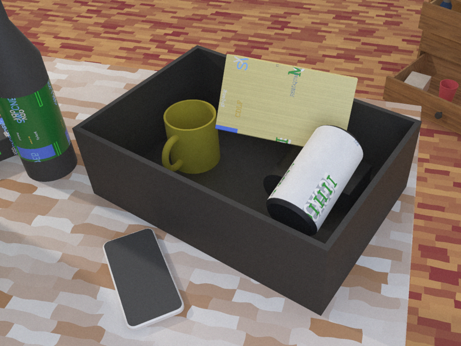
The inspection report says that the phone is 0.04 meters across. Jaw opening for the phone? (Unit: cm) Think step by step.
Real size = 4.0 cm (as stated)
No estimate is needed, so the answer is 4.0 cm.
